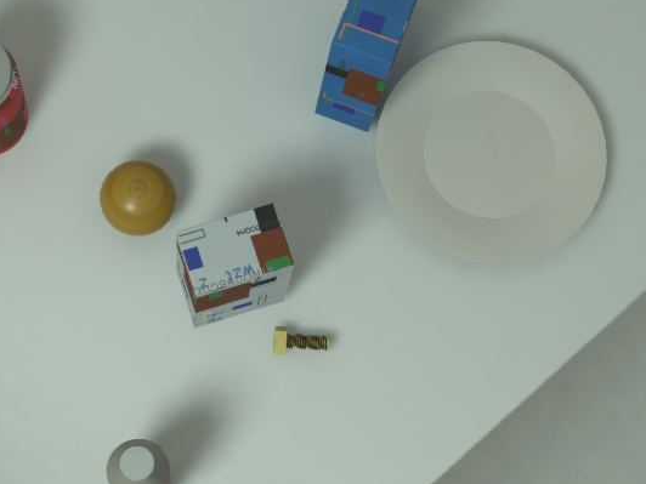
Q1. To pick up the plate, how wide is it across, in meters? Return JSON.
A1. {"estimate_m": 0.24}

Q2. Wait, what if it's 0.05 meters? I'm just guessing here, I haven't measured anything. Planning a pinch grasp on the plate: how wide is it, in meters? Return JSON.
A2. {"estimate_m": 0.24}

